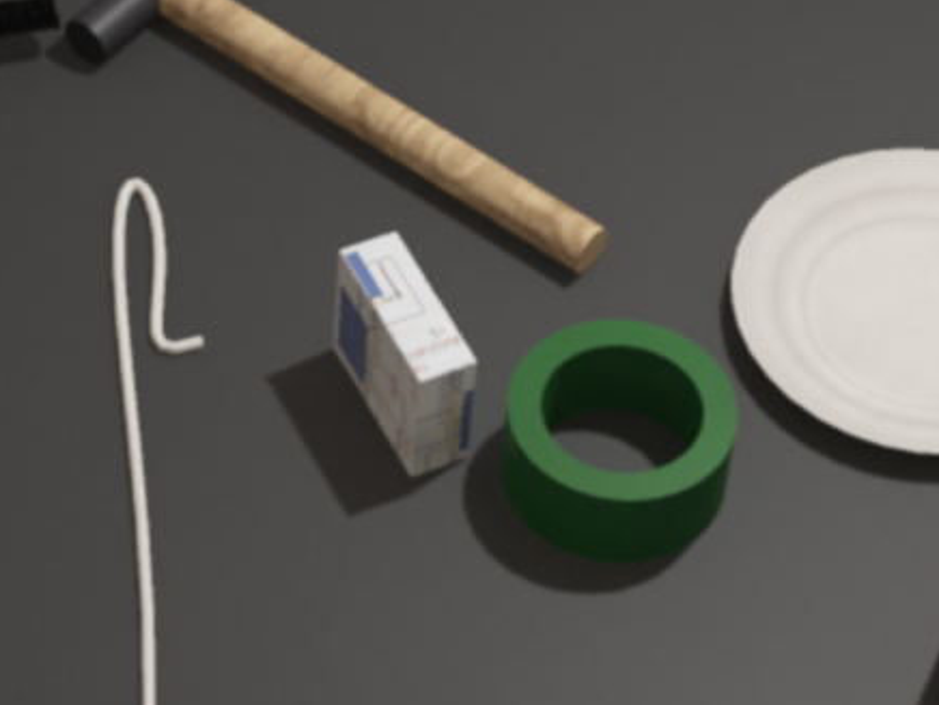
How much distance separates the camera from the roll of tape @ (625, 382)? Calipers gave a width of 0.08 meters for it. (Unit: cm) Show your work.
Real span ~ 8.0 cm (from the question)
Edge pixels: (505, 422), (728, 460)
Span in the image = sqrt((728 - 505)**2 + (460 - 422)**2) = 226 px
Focal length ~ 4720 px
Depth = focal length * real span / span in the image = 4720 * 8.0 / 226 = 167.1 cm
